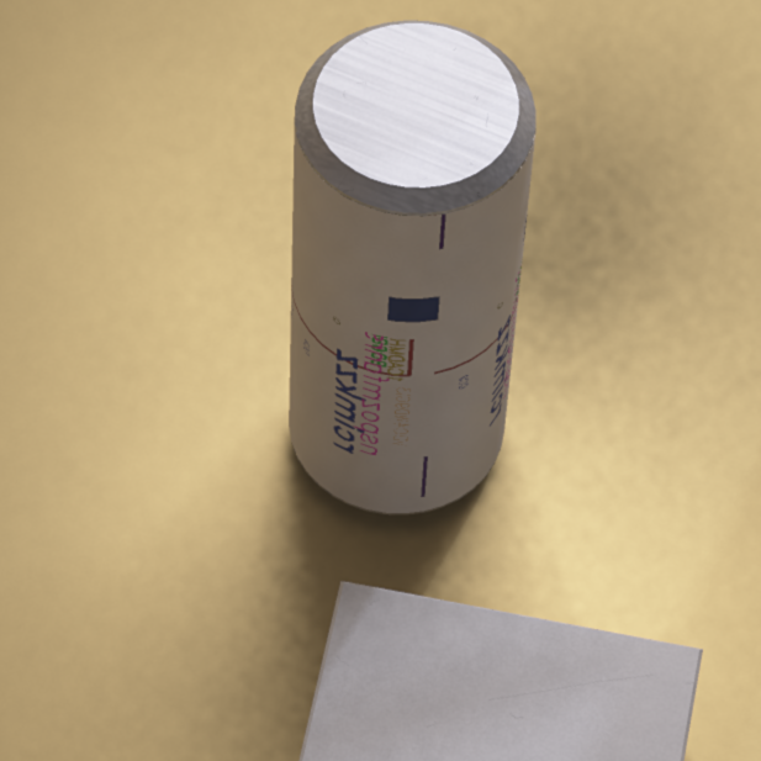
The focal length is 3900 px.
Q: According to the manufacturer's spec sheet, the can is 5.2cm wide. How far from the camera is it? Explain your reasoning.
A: Actual size = 5.2 cm (your figure)
Edge pixels: (291, 262), (520, 273)
Apparent size = √((520 - 291)² + (273 - 262)²) = 229 px
Distance = focal length × actual size / apparent size = 3900 × 5.2 / 229 = 88.6 cm
